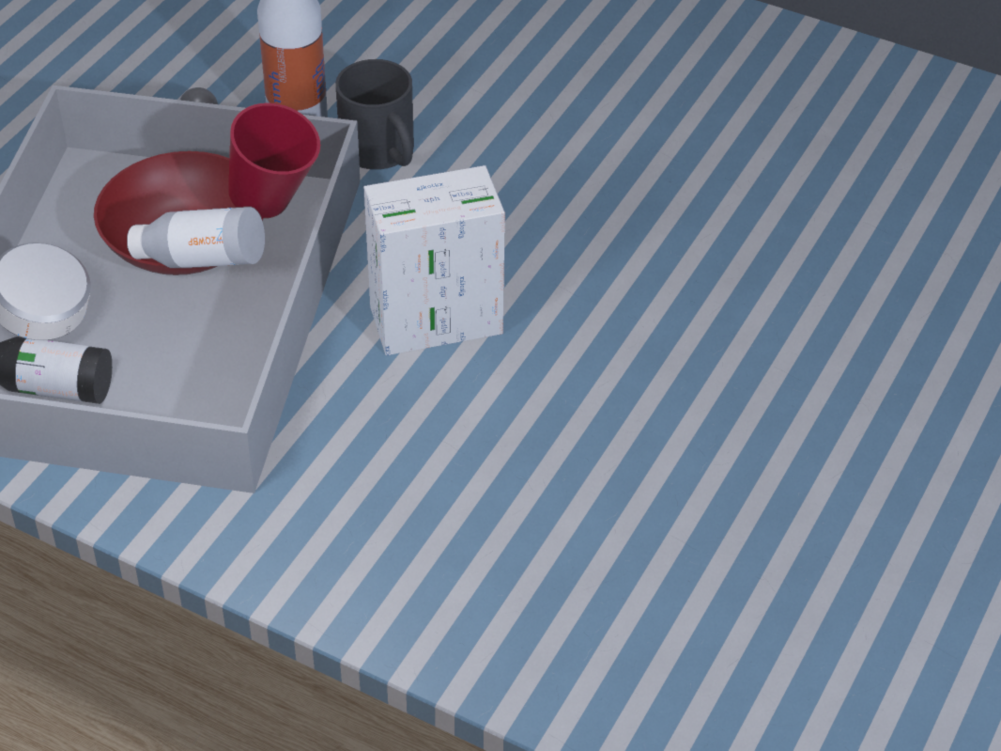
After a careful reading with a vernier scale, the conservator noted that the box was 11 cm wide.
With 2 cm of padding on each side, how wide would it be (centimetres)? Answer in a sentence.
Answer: That would be 15 cm.
